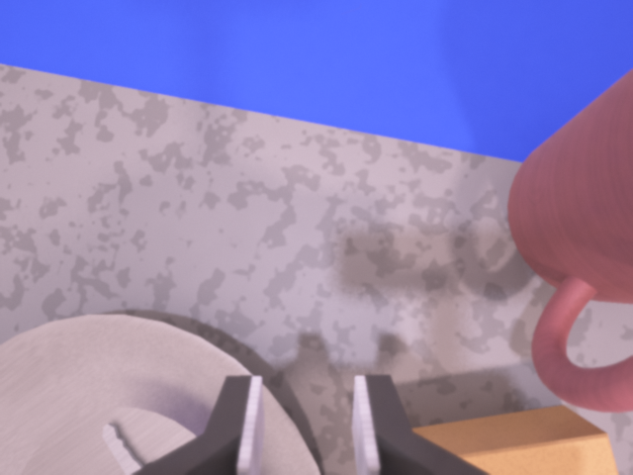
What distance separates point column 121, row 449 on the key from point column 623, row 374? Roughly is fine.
7 in

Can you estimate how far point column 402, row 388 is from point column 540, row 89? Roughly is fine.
5 in

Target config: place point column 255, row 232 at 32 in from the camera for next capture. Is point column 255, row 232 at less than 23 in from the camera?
Yep

